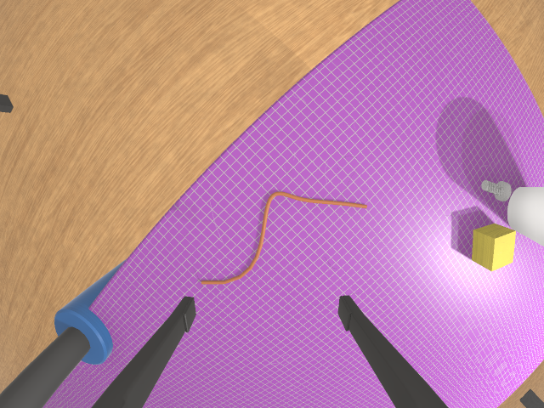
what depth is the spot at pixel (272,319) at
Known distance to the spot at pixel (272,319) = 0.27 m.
0.27 m
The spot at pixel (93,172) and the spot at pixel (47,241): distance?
About 0.551 m
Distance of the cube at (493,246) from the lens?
About 0.219 m
